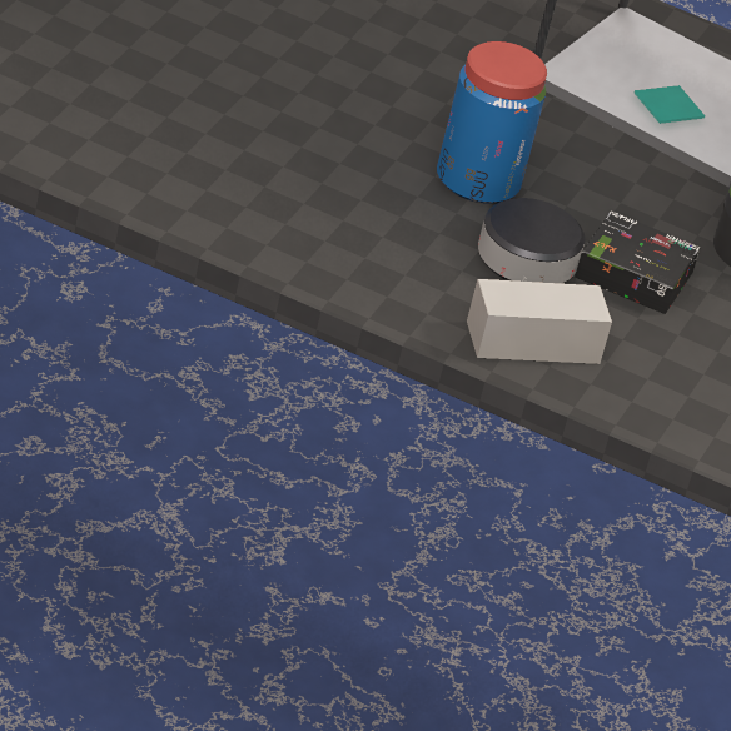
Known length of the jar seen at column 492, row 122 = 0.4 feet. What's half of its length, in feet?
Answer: 0.2 feet
